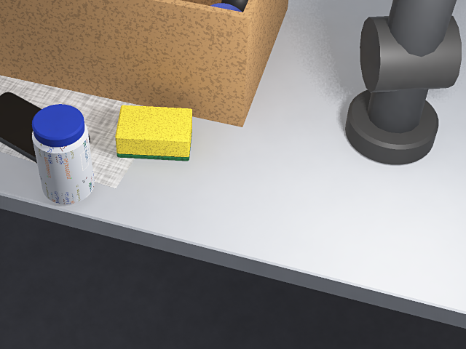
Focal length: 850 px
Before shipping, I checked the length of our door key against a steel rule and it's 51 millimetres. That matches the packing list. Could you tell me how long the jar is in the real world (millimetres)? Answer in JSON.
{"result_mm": 117}
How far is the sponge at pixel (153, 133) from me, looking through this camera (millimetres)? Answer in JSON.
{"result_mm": 1004}
